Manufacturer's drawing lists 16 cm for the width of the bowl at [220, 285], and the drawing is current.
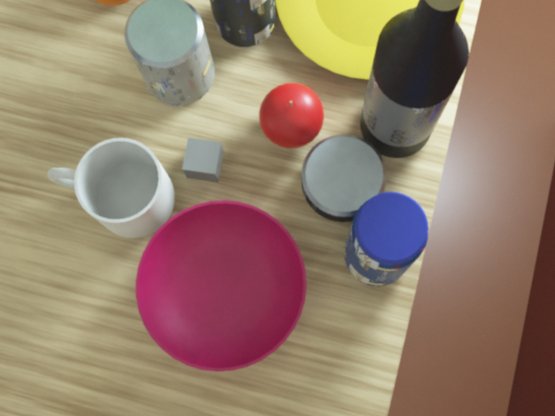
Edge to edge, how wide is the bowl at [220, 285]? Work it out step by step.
True size = 16.0 cm (as stated)
So the width is 16.0 cm.
